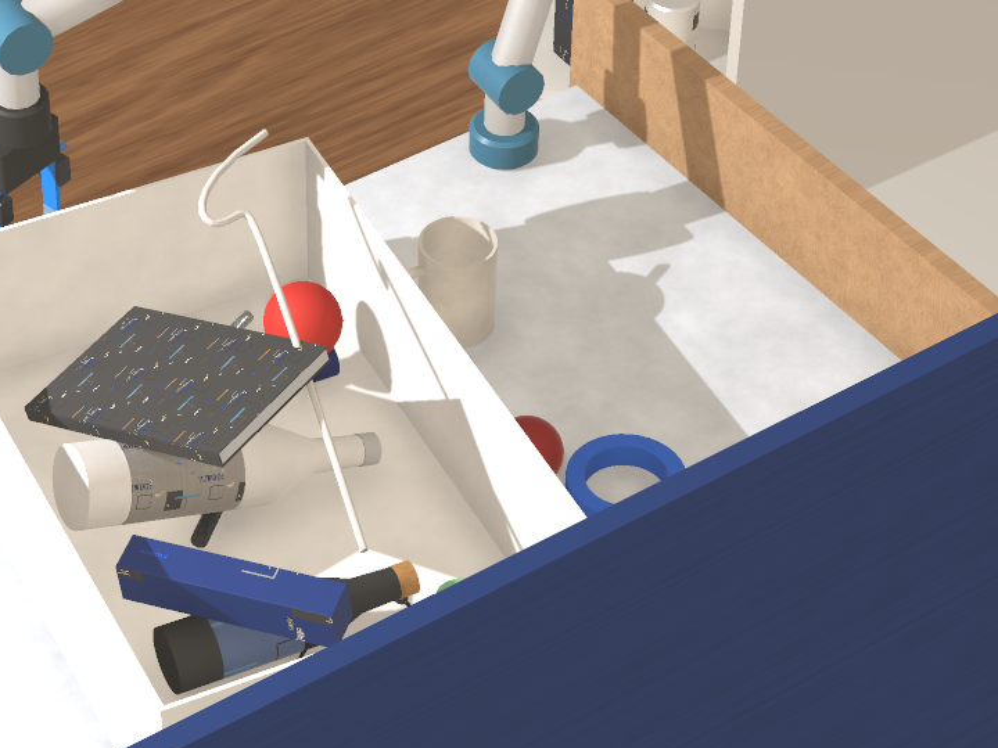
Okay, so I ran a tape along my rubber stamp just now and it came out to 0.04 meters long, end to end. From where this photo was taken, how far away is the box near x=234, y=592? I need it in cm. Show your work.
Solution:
Physical span ~ 20.4 cm
Endpoints: (117, 564), (351, 618)
Span in the image = sqrt((351 - 117)**2 + (618 - 564)**2) = 240 px
Focal length ~ 3280 px
Distance = focal length * physical span / span in the image = 3280 * 20.4 / 240 = 278.8 cm
